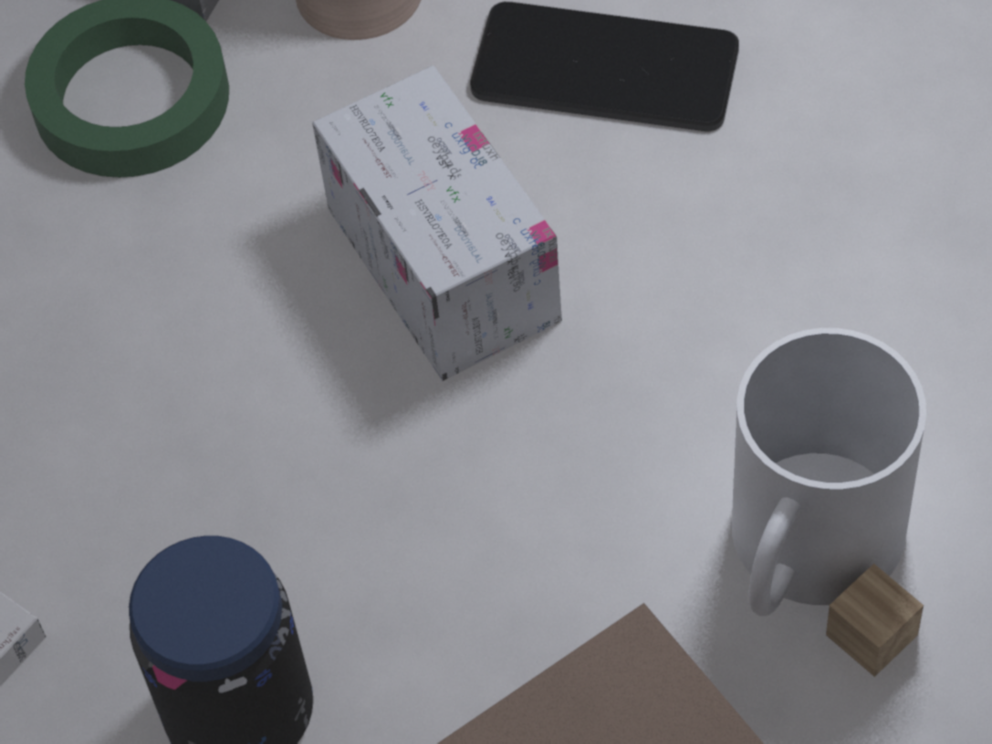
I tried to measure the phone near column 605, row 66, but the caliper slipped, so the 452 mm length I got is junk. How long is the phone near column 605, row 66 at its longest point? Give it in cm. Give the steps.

Distance from the camera ~ 140.2 cm
Edge pixels: (479, 48), (731, 82)
Size in pixels = sqrt((731 - 479)**2 + (82 - 48)**2) = 254 px
Focal length ~ 2550 px
Physical size = distance from the camera * size in pixels / focal length = 140.2 * 254 / 2550 = 14.0 cm
